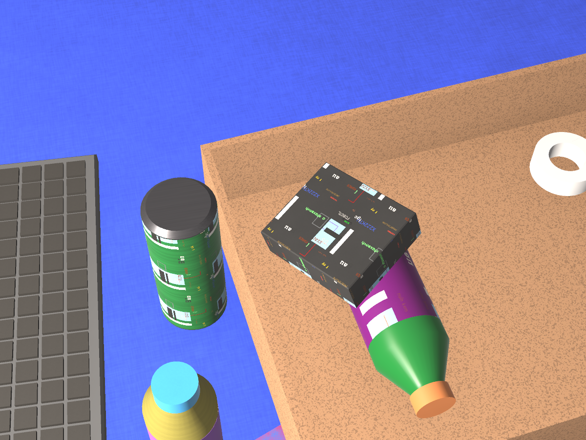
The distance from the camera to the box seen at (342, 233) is 672 mm.
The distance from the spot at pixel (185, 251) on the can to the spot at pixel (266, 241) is 89 mm.
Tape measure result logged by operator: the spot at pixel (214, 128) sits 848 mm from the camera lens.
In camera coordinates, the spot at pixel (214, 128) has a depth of 848 mm.
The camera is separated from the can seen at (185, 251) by 631 mm.
